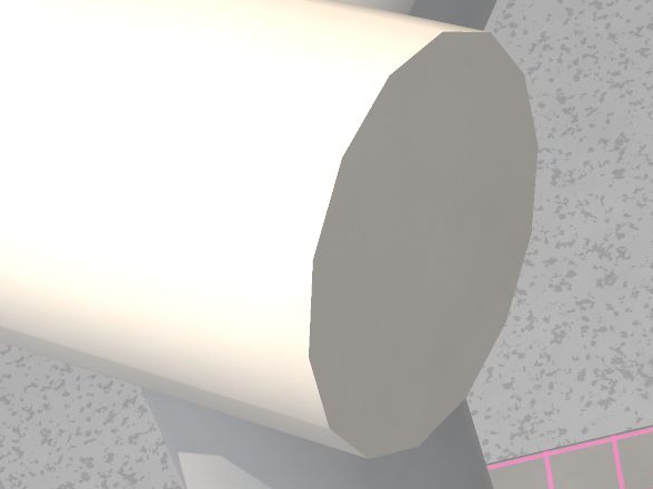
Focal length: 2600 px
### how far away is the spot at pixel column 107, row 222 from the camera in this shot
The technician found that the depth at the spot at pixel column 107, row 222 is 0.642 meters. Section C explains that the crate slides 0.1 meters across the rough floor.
0.642 meters

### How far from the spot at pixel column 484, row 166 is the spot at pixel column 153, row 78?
~0.091 meters

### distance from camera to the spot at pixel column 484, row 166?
~0.673 meters

